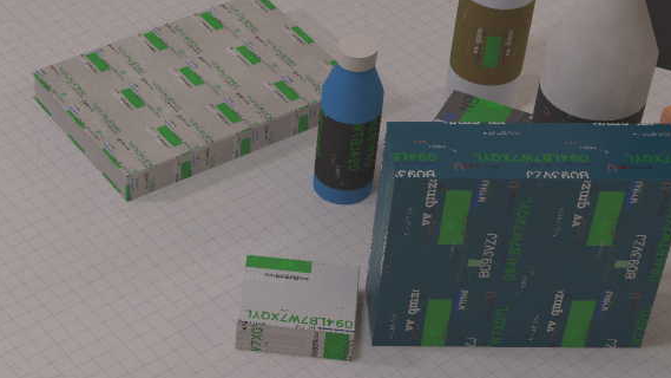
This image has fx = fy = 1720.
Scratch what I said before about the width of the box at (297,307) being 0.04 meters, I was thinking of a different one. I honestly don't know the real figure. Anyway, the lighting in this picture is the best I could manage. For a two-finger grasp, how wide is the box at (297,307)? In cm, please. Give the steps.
Depth ≈ 124.8 cm
Edge pixels: (240, 301), (355, 313)
Size in the image = sqrt((355 - 240)^2 + (313 - 301)^2) = 116 px
True size = depth * size in the image / focal length = 124.8 * 116 / 1720 = 8.4 cm
